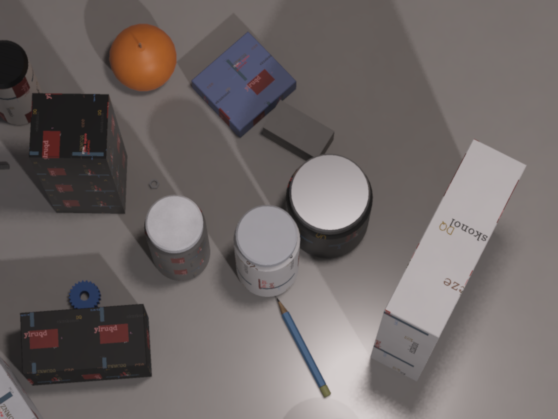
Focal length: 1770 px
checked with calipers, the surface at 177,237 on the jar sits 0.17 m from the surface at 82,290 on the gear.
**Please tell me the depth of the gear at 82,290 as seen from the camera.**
About 1.87 m.

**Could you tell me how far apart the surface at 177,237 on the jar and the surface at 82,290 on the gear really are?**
0.17 m.

